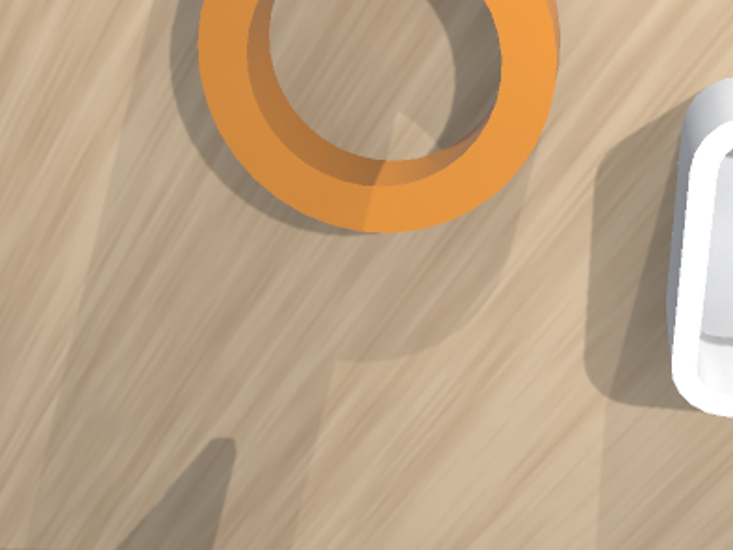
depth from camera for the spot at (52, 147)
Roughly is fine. 38 cm
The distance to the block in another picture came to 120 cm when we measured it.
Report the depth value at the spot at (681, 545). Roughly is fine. 40 cm
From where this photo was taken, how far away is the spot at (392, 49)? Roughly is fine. 34 cm
